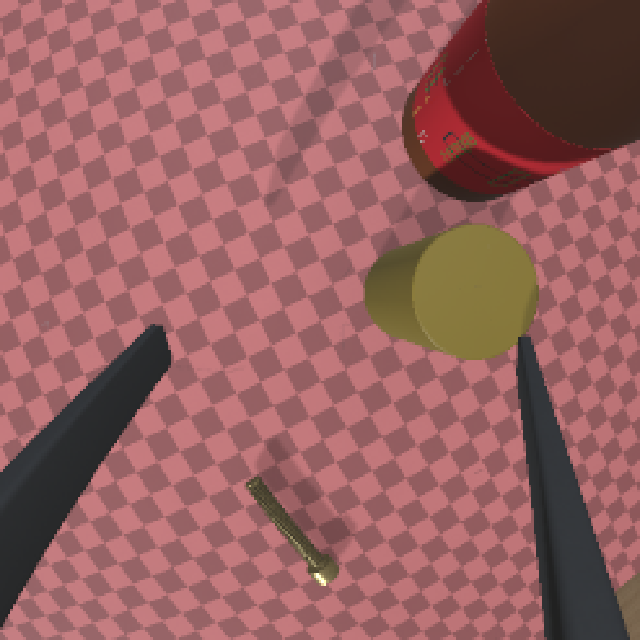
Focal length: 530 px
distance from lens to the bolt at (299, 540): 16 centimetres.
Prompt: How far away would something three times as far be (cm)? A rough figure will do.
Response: 48 centimetres

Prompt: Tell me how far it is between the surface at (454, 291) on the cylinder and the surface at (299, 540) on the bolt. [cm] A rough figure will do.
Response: Around 10 centimetres

